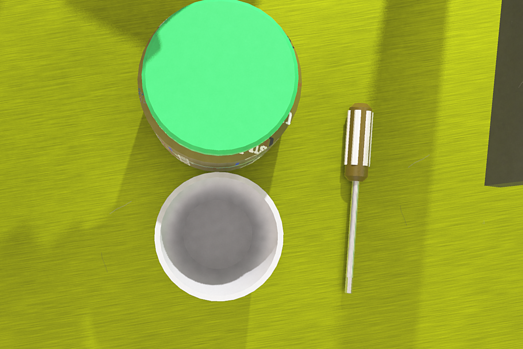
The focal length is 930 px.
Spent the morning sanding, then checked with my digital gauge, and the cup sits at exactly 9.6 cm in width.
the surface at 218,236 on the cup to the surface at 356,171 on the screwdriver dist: 13 cm
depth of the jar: 65.5 cm
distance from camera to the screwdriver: 79.1 cm
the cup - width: 9.6 cm
